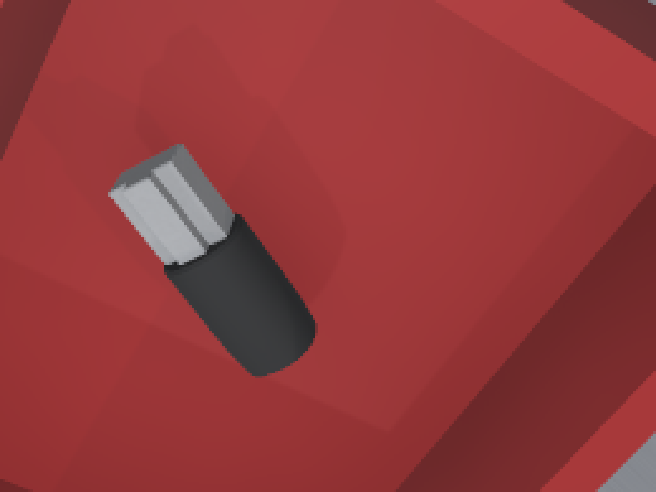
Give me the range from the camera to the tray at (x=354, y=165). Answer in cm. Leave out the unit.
14.9
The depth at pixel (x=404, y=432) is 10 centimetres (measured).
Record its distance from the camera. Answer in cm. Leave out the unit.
10
